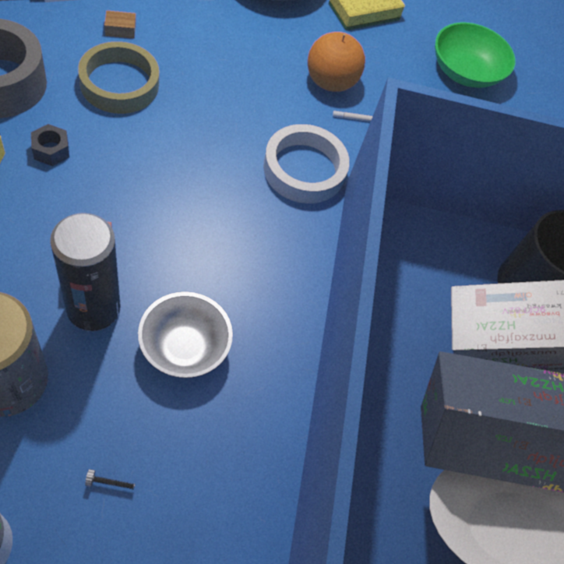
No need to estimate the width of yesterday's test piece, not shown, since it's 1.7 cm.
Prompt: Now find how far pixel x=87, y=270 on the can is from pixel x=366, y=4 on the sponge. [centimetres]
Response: 59.4

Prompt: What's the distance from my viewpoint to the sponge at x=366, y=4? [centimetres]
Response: 96

